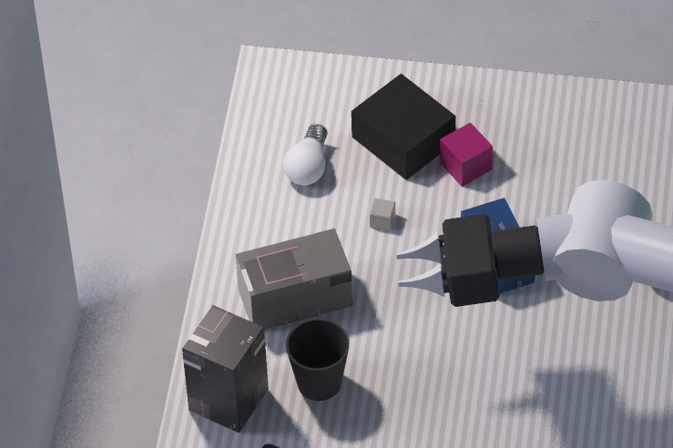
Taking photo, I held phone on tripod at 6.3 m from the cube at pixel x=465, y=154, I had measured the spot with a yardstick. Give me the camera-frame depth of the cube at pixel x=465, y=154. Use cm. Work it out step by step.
Distance from the camera = 630.0 cm (given)
Answer: 630.0 cm
